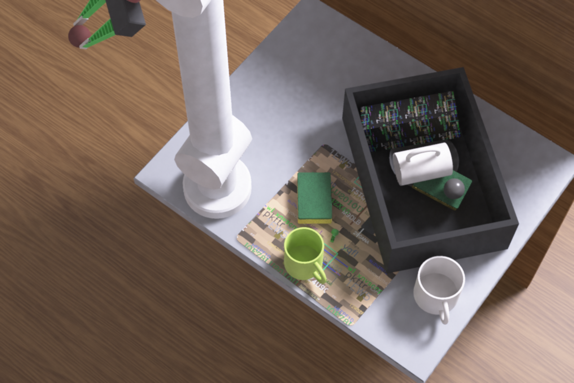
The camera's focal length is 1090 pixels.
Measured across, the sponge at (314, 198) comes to 0.2 feet.
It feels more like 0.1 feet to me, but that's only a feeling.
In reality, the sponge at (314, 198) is 0.2 feet wide.
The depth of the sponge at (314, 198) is 7.5 feet.
